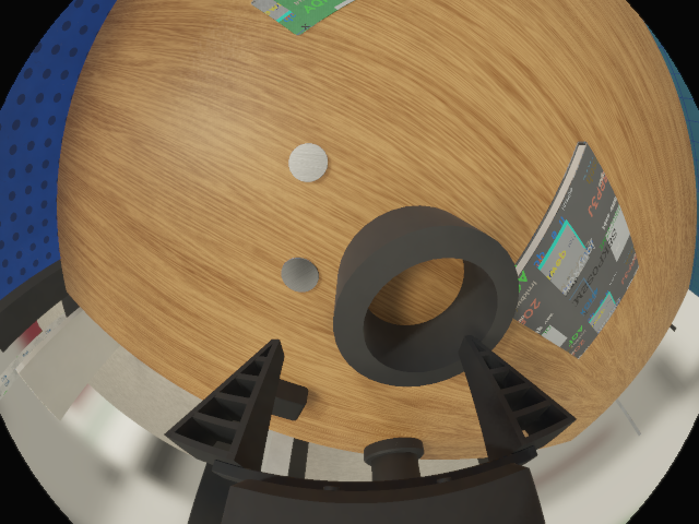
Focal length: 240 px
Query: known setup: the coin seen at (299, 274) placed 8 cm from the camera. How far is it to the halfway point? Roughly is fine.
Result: 4 cm
